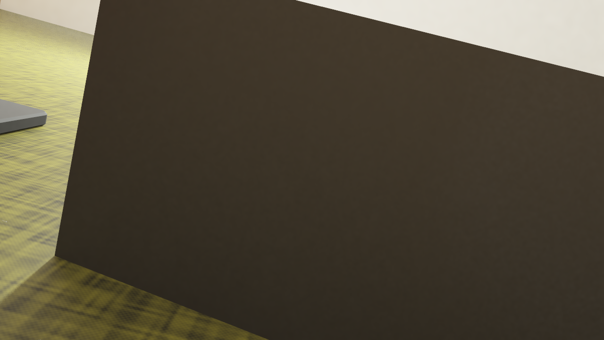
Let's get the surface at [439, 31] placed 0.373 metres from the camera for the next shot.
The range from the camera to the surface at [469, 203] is 0.147 metres.
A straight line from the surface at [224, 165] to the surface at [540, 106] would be 0.106 metres long.
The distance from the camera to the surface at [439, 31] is 3.479 metres.
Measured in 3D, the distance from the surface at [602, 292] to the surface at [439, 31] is 3.642 metres.
